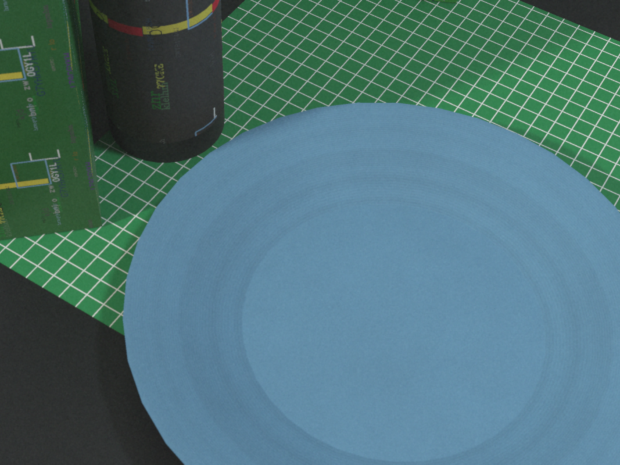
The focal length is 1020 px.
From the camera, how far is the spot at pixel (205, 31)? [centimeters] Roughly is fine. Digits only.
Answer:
47
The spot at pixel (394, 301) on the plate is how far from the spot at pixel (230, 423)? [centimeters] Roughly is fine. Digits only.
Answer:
10
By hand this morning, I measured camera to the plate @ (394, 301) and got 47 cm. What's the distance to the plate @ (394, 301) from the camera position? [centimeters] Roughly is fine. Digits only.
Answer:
47
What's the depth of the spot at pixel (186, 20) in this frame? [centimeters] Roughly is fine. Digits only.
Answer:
45
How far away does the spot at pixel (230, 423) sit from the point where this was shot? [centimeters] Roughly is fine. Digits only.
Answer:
42
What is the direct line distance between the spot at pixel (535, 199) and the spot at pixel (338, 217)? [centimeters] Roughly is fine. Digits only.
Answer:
10
